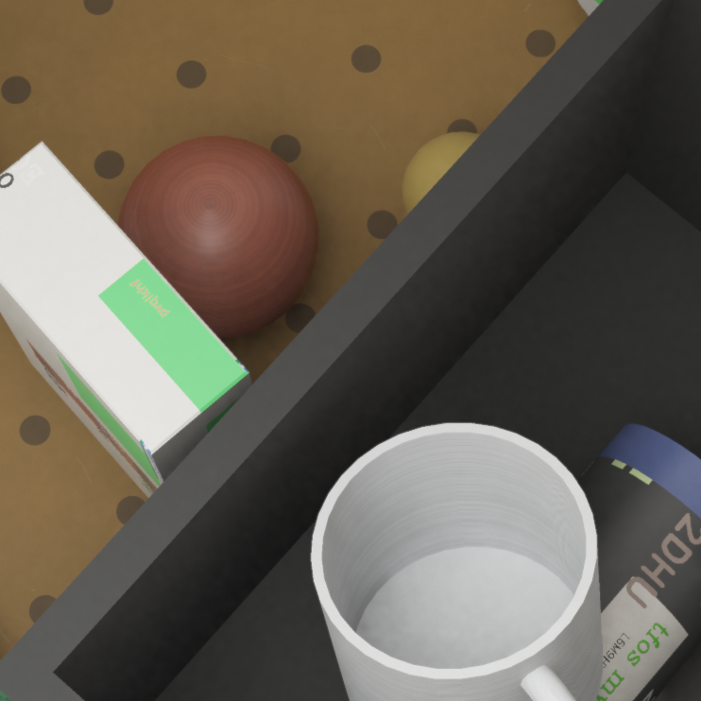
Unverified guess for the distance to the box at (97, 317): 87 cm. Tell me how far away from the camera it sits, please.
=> 66.2 cm or so.
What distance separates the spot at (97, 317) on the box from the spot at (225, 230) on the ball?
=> I'd say 11.4 cm.
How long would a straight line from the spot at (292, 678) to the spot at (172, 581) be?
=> The distance is about 13 cm.
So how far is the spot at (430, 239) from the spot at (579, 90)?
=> approx 6.4 cm
